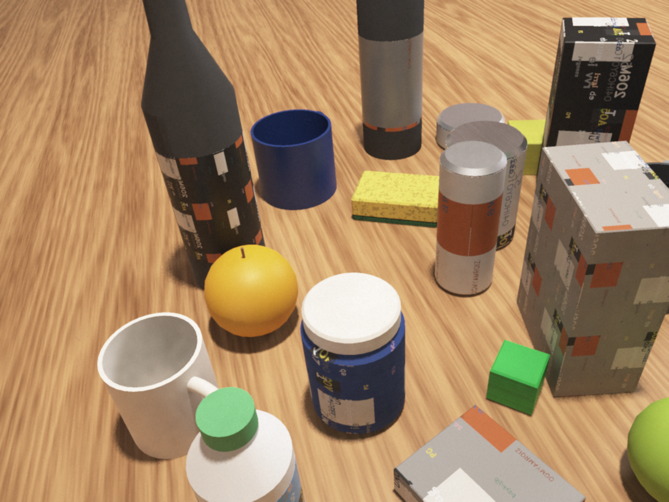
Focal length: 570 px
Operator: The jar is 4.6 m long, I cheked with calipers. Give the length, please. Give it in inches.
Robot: It looks closer to 4.6in, so I'd double-check that 4.6 m.
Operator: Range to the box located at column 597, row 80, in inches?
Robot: 20.4in
